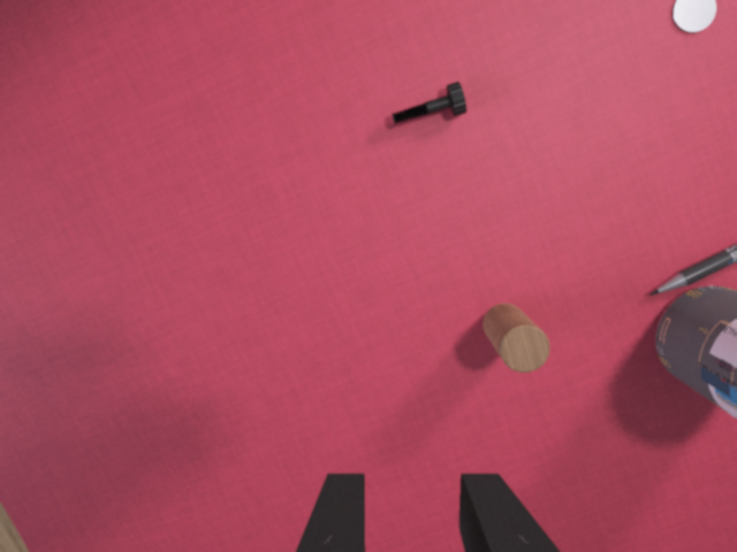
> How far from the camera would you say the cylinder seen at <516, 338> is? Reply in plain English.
It's 31.2 centimetres away.
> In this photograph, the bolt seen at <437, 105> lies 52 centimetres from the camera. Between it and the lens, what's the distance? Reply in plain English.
52 centimetres from the camera.
